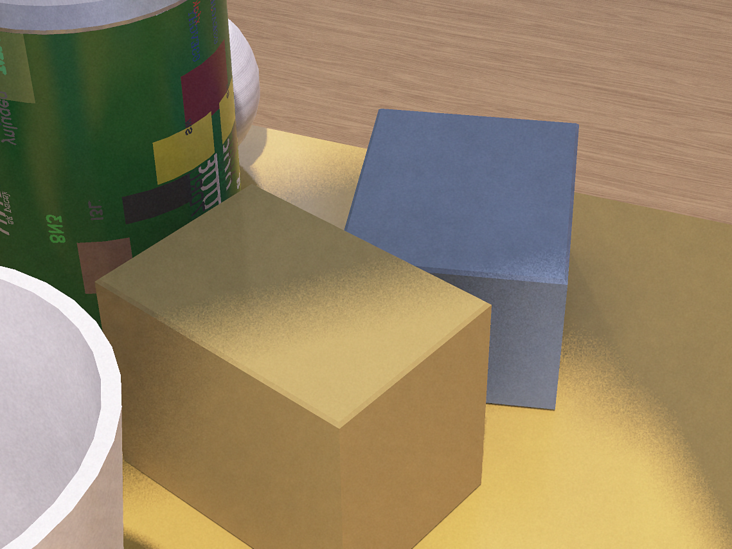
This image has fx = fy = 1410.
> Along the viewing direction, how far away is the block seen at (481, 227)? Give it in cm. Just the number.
36.3
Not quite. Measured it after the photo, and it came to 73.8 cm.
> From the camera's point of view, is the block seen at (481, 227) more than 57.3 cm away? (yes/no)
Yes.
